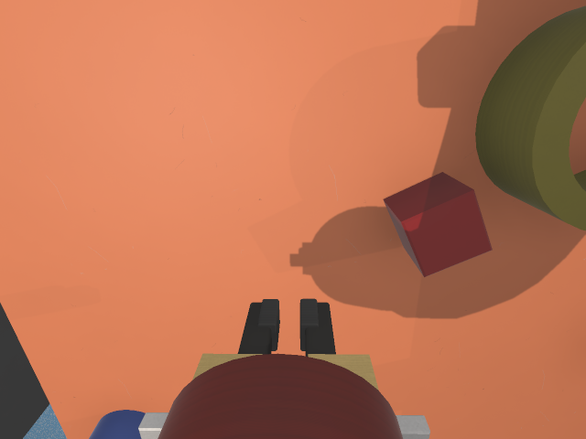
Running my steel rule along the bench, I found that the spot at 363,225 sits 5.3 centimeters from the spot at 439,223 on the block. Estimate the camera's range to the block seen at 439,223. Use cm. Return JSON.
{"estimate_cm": 16.4}
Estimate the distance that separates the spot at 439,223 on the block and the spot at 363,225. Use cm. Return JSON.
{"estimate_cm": 5.3}
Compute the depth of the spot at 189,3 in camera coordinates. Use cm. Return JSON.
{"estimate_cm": 16}
